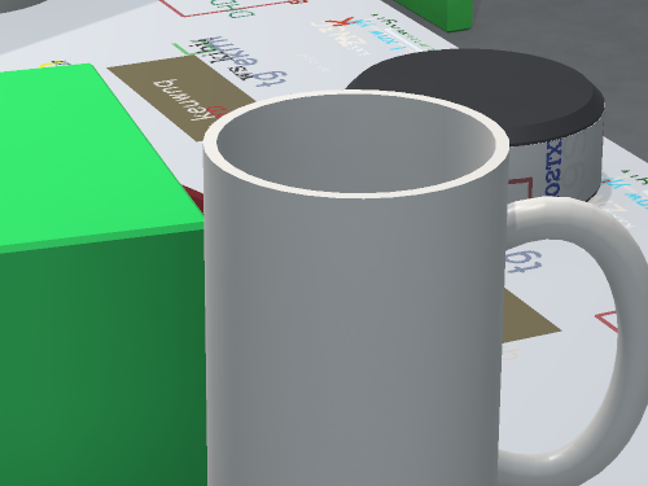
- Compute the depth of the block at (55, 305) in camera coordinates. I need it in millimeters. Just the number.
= 597
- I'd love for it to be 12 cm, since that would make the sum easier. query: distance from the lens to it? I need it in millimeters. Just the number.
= 597
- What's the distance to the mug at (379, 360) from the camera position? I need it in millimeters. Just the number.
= 555
